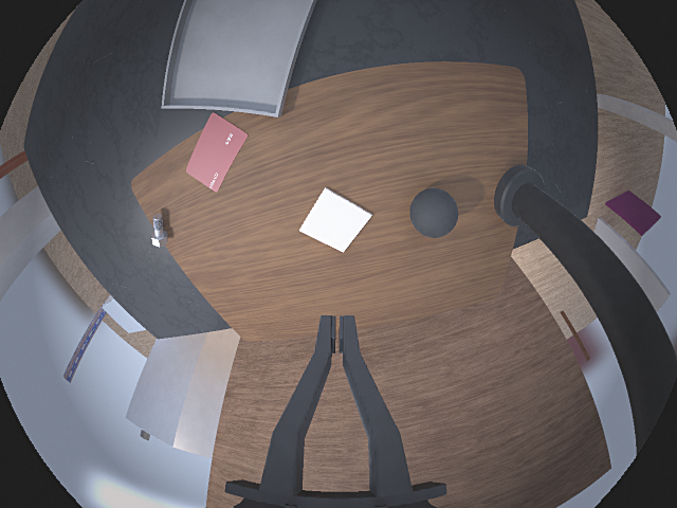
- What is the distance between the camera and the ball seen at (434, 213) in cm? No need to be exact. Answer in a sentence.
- The ball seen at (434, 213) is at a depth of 21 cm.
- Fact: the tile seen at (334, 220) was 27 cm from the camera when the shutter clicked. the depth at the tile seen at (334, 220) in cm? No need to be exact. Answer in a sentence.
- Along the camera's viewing axis, the tile seen at (334, 220) is 27 cm out.
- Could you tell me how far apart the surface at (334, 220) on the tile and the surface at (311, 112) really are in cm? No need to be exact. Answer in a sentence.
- From the surface at (334, 220) on the tile to the surface at (311, 112) it is 13 cm.
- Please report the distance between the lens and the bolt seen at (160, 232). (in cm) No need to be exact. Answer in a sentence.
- Along the camera's viewing axis, the bolt seen at (160, 232) is 26 cm out.
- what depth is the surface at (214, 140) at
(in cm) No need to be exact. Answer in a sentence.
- The surface at (214, 140) sits 21 cm from the camera.
